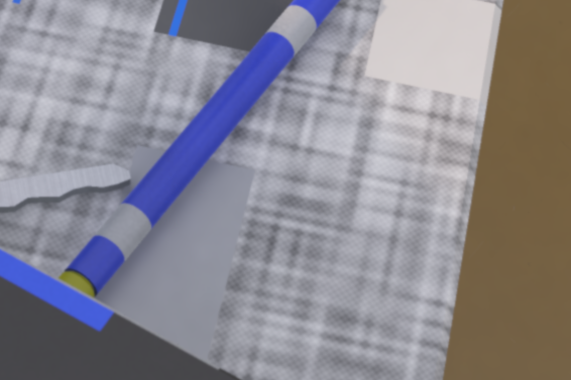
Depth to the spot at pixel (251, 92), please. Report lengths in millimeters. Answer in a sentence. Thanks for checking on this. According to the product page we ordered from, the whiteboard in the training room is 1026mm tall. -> The spot at pixel (251, 92) sits 382mm from the camera.
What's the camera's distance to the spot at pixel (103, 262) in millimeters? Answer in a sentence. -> In camera coordinates, the spot at pixel (103, 262) has a depth of 353mm.
